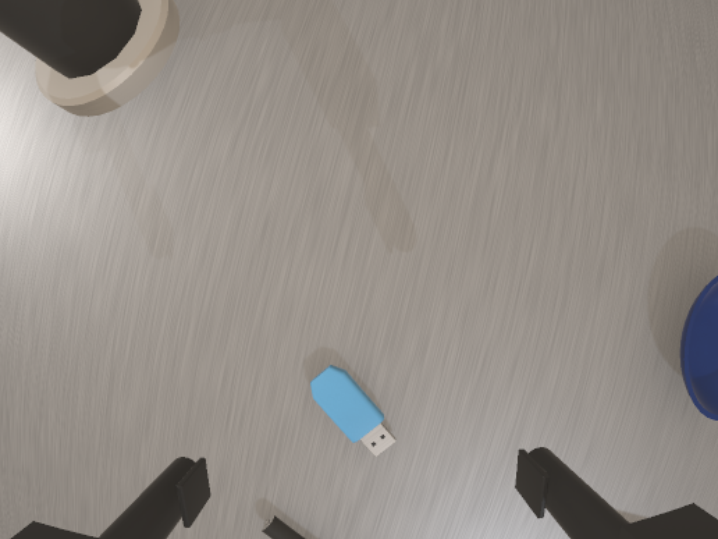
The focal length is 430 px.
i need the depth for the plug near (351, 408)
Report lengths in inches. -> approximately 7.1 inches
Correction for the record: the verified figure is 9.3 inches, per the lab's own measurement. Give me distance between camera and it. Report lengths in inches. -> 9.3 inches
